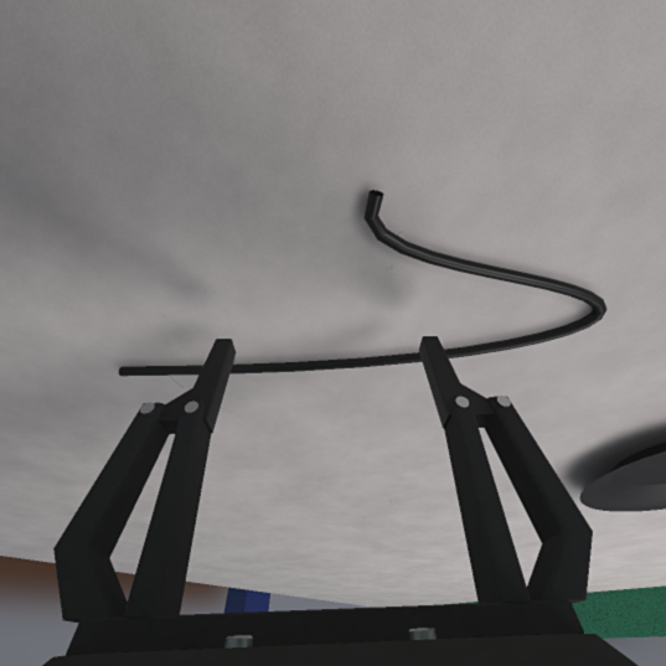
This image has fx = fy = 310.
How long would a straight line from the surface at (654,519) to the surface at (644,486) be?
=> 177mm.
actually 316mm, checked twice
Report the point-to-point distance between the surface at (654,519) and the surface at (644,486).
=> 316mm.
